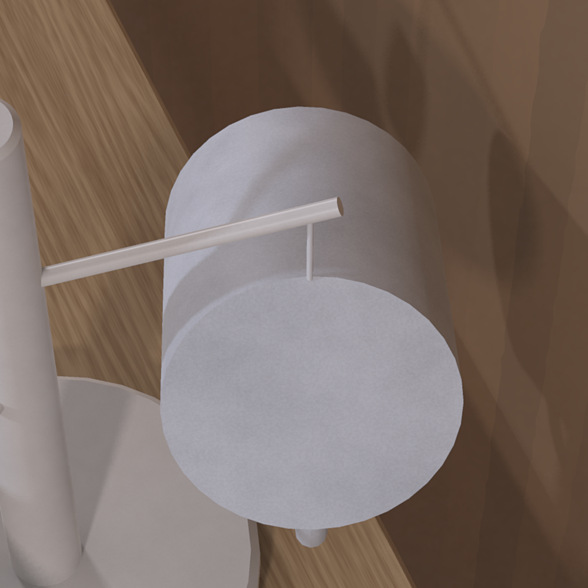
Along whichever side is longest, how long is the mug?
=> Around 13.4cm long.
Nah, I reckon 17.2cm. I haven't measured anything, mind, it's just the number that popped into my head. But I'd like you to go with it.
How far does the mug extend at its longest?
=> About 13.4cm.
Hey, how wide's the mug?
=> I'd put it at 8.5cm.
